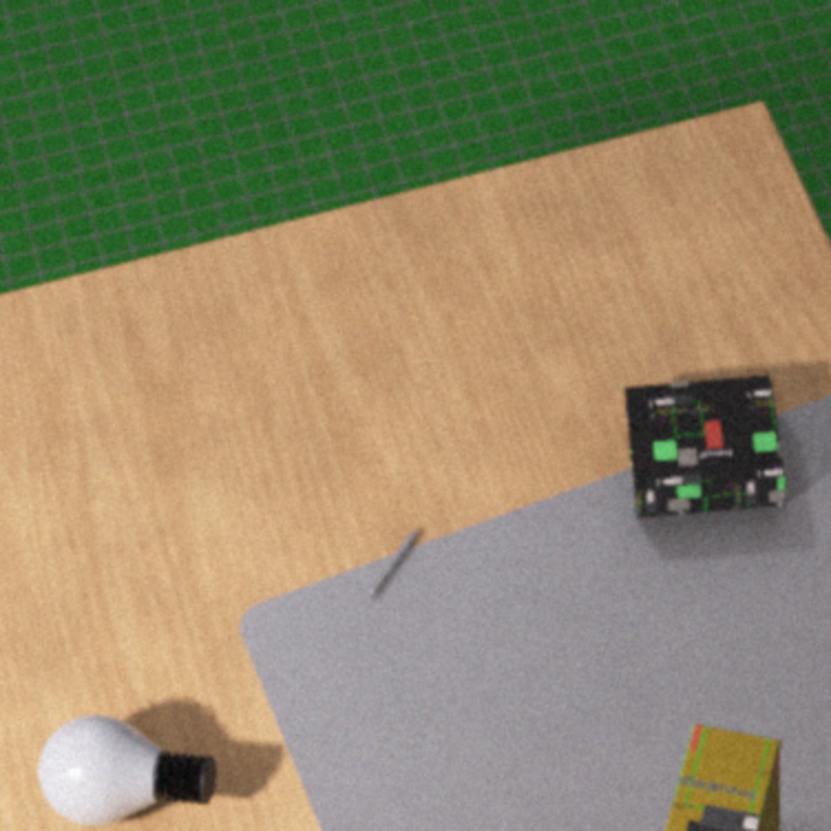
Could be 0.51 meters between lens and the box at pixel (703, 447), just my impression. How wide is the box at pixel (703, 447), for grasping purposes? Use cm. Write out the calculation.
Depth: about 149.0 cm
Edge pixels: (631, 452), (779, 439)
Size in the image = sqrt((779 - 631)^2 + (452 - 439)^2) = 149 px
Focal length: about 2740 px
Real size = depth * size in the image / focal length = 149.0 * 149 / 2740 = 8.1 cm
